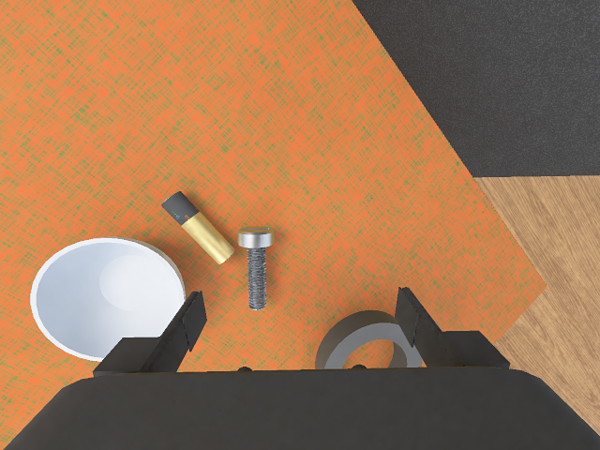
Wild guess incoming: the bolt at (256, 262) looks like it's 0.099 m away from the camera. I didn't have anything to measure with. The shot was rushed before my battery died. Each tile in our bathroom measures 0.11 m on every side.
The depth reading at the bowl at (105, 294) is 0.194 m.
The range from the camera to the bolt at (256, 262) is 0.197 m.
